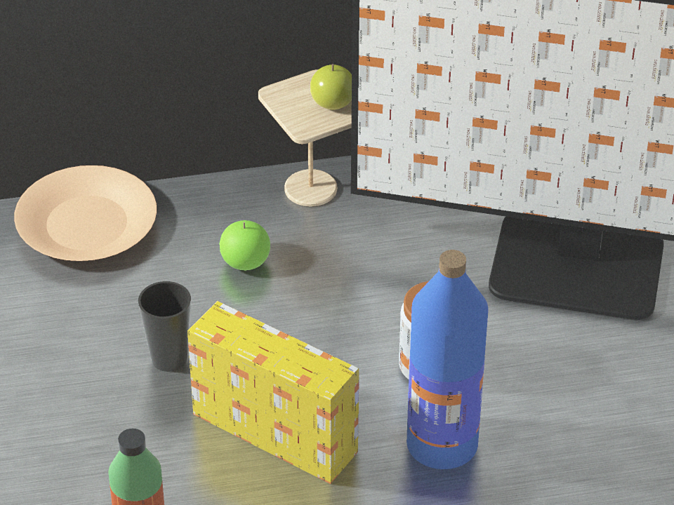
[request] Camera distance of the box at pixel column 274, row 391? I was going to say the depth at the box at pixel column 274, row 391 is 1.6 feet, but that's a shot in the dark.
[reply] 7.9 feet
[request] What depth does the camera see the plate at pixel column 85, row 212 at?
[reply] 9.2 feet
